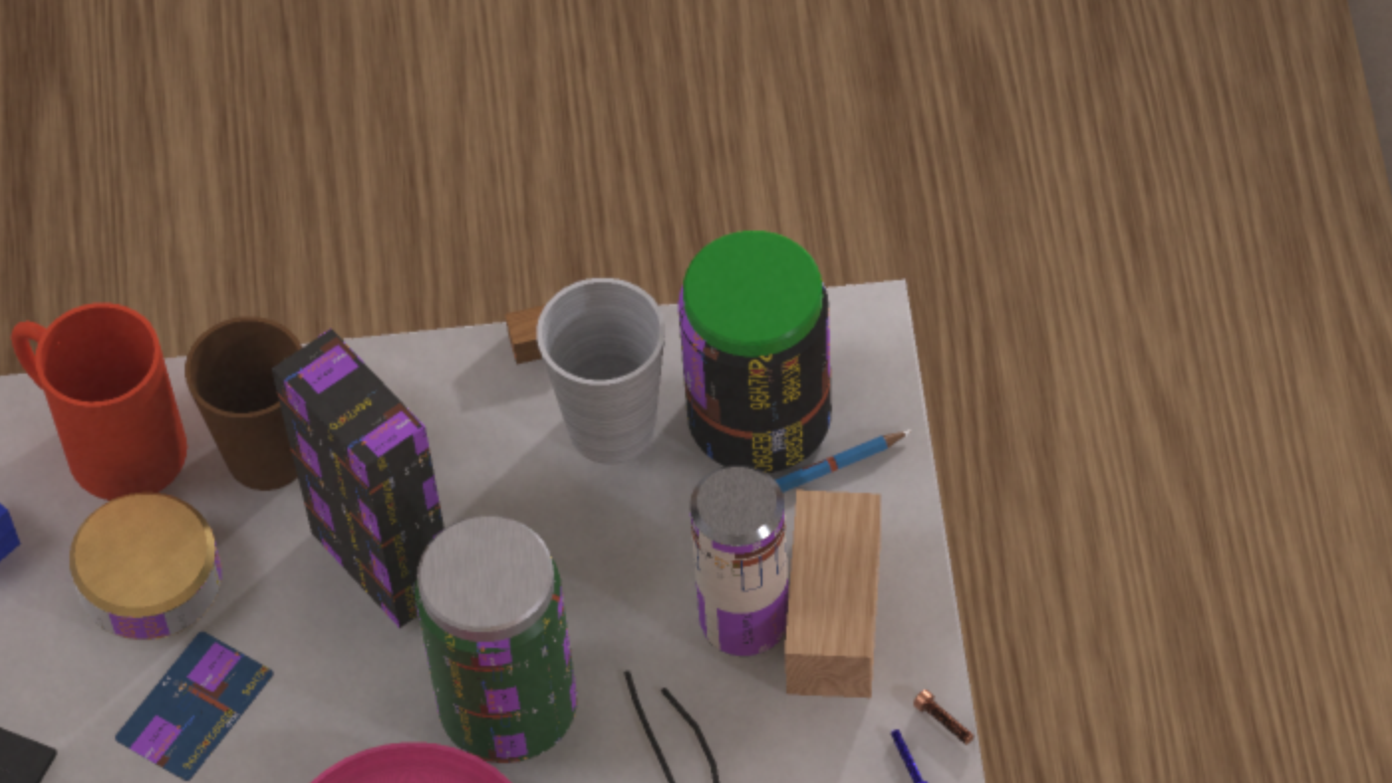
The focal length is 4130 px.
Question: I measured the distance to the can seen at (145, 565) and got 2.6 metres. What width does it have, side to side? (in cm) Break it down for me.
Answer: Depth = 260.0 cm (your figure)
Edges: (76, 589), (215, 542)
Apparent size = √((215 − 76)² + (589 − 542)²) = 147 px
Real size = depth × apparent size ÷ focal length = 260.0 × 147 ÷ 4130 = 9.3 cm
